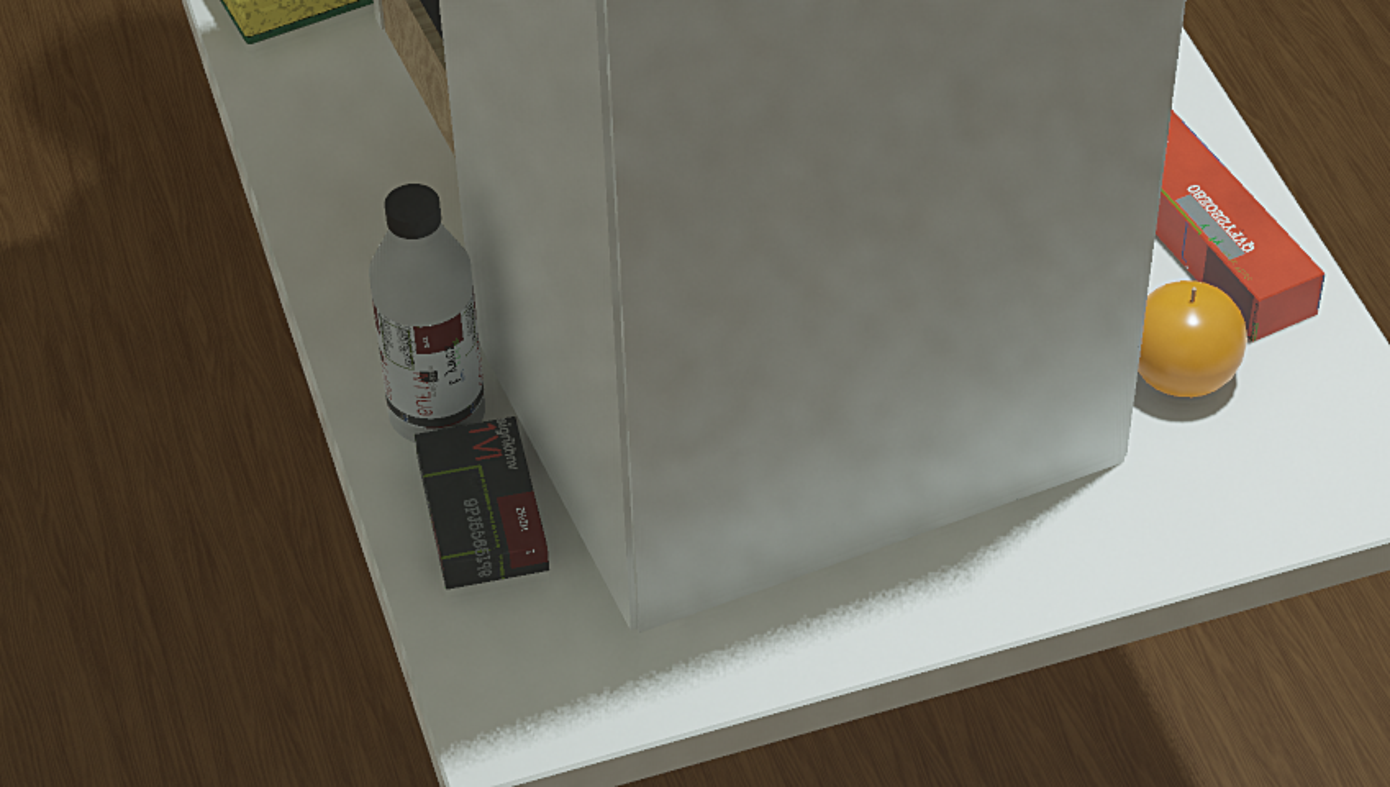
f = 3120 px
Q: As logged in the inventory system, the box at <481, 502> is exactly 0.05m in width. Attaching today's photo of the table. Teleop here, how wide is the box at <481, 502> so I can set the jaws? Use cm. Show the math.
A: True size ≈ 5.0 cm, as given
Answer: 5.0 cm
